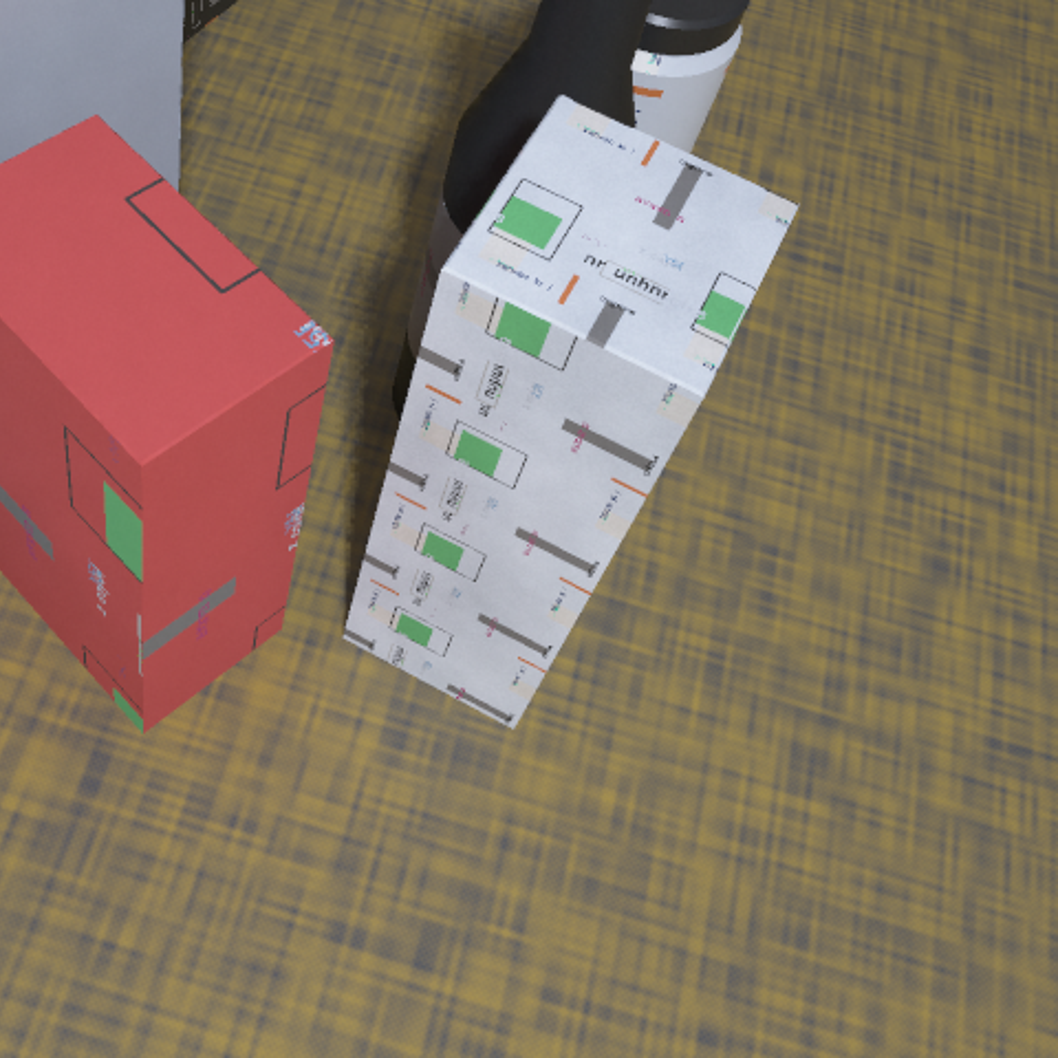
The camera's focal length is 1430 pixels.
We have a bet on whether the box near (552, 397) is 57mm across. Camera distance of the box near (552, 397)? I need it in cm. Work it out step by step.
Actual span ≈ 6.8 cm
Opposite edges: (419, 348), (660, 469)
Span in the image = √((660 - 419)² + (469 - 348)²) = 270 px
Distance = focal length × actual span / span in the image = 1430 × 6.8 / 270 = 36.0 cm
